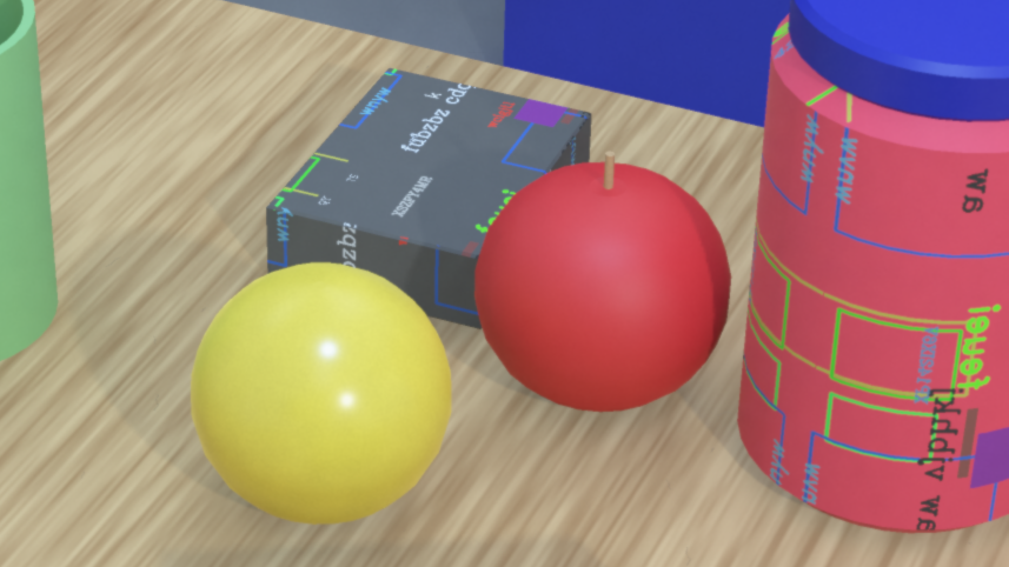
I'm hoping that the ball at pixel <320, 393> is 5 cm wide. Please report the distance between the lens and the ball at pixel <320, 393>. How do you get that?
Real size ~ 6.5 cm
Edges: (191, 393), (451, 393)
Size in pixels = 451 - 191 = 260 px
Focal length ~ 2840 px
Depth = focal length * real size / size in pixels = 2840 * 6.5 / 260 = 71.0 cm
